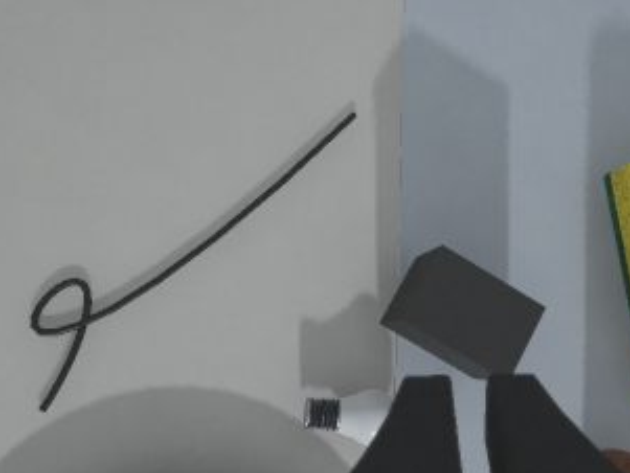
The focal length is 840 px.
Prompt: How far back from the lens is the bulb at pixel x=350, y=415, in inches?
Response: 14 in

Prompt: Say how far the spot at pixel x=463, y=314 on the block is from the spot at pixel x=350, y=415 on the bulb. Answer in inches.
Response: 2.6 in

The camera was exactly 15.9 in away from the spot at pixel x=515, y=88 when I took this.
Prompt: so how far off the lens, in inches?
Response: 15.9 in

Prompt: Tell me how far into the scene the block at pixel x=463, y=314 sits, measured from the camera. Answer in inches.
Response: 13.3 in

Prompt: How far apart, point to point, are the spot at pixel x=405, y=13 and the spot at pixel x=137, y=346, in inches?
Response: 7.8 in

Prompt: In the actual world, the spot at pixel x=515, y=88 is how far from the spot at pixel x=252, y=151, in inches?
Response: 5.2 in

